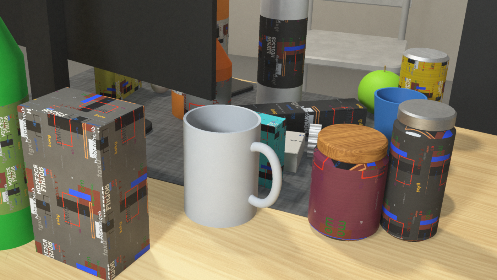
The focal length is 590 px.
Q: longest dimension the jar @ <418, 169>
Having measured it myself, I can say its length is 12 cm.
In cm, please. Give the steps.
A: Real span = 12.0 cm (your figure)
No estimate is needed, so the answer is 12.0 cm.
